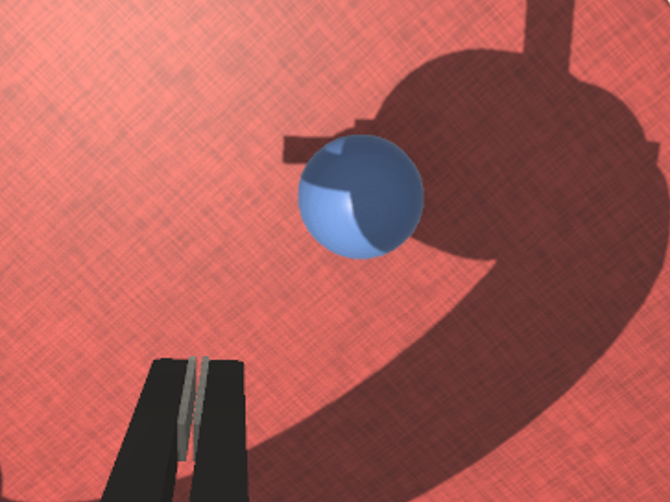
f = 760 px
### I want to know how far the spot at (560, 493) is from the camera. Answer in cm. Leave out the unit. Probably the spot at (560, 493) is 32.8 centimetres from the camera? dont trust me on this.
45.3

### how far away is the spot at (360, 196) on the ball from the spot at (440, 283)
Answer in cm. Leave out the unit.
9.8

